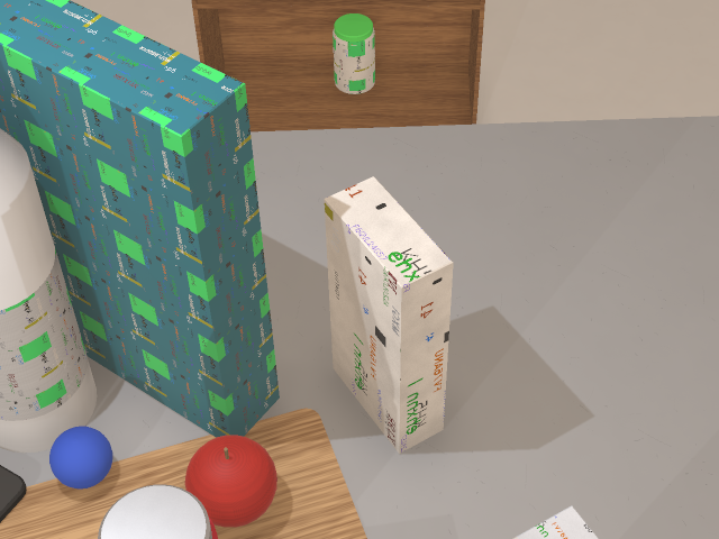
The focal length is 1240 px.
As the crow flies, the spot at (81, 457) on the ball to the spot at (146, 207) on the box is 8in.
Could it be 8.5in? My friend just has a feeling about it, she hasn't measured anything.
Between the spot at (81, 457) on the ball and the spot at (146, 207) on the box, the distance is 8in.
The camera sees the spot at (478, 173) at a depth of 42.1in.
